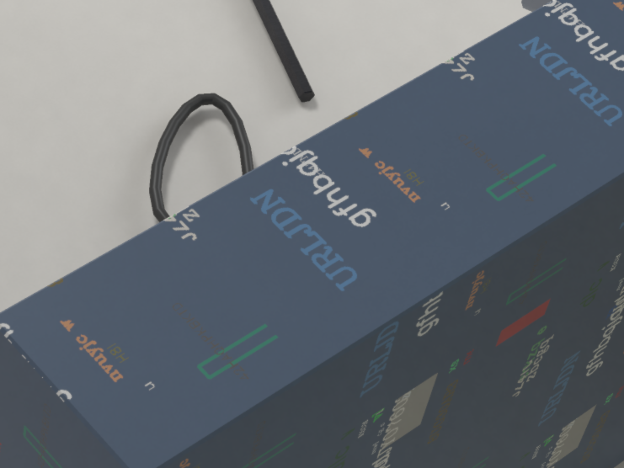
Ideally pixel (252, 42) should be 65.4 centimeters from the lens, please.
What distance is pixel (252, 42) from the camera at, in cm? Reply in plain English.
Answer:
The camera is 91.7 centimeters from pixel (252, 42).
